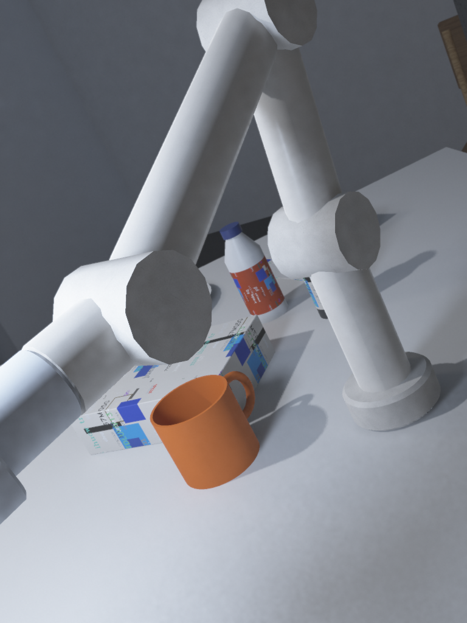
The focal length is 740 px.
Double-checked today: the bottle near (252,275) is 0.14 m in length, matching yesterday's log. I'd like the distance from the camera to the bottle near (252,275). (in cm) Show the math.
Physical size = 14.0 cm (from the question)
Opposite edges: (227, 224), (274, 319)
Apparent size = √((274 - 227)² + (319 - 224)²) = 106 px
Depth = focal length · physical size / apparent size = 740 · 14.0 / 106 = 97.7 cm
